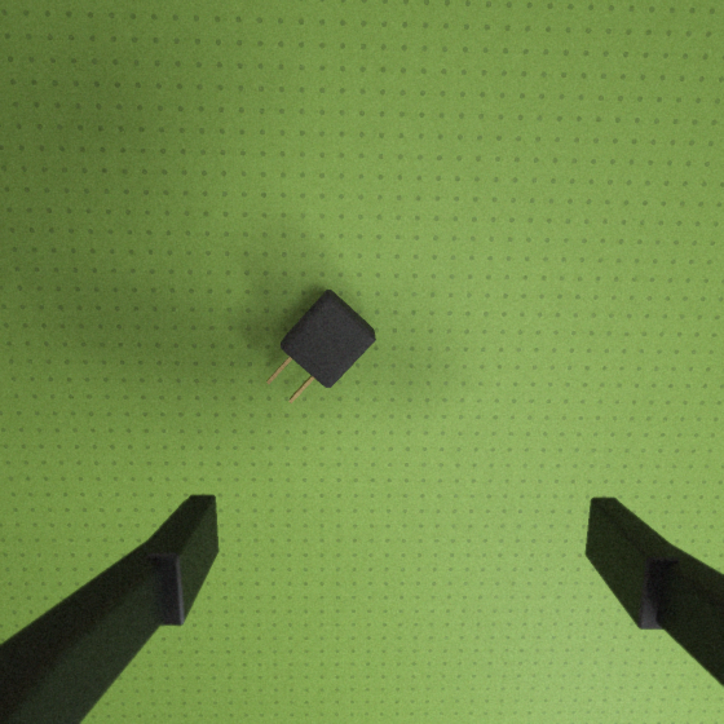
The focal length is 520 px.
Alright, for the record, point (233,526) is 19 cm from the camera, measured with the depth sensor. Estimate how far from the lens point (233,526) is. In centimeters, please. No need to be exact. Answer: 19 cm
